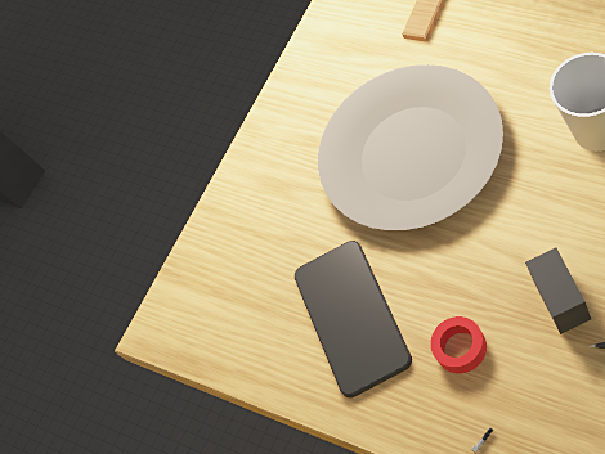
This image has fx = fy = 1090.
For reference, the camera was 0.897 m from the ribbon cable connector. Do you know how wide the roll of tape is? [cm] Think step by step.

Distance from the camera ≈ 102.5 cm
Edge pixels: (439, 363), (478, 325)
Size in the image = sqrt((478 - 439)^2 + (363 - 325)^2) = 54 px
Actual size = distance from the camera * size in the image / focal length = 102.5 * 54 / 1090 = 5.1 cm
